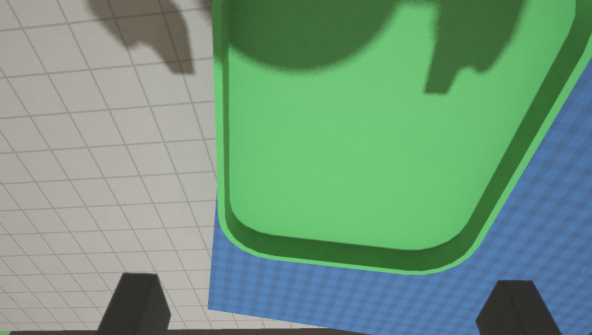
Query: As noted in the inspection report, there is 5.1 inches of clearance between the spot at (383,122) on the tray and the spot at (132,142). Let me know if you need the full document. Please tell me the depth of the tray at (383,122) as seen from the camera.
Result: Along the camera's viewing axis, the tray at (383,122) is 7.6 inches out.
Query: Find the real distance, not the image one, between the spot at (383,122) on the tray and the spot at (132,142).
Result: The Euclidean distance from the spot at (383,122) on the tray to the spot at (132,142) measures 5.1 inches.
